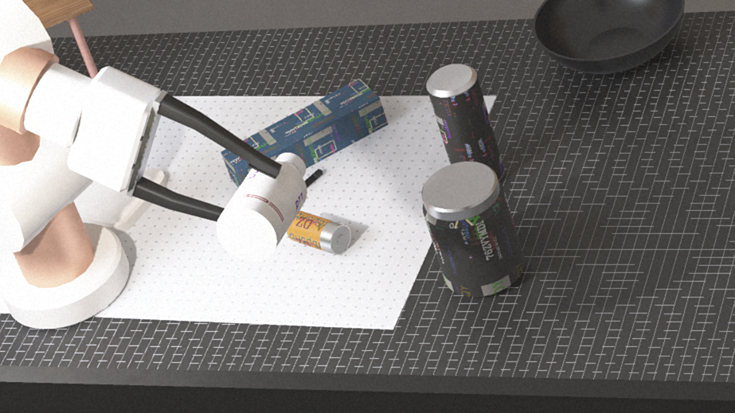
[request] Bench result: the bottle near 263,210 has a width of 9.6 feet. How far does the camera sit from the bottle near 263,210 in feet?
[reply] 7.4 feet.
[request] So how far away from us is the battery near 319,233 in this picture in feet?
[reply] Maybe 8.5 feet.
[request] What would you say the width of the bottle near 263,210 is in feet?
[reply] 9.6 feet can't be right. It looks like about 0.2 feet.
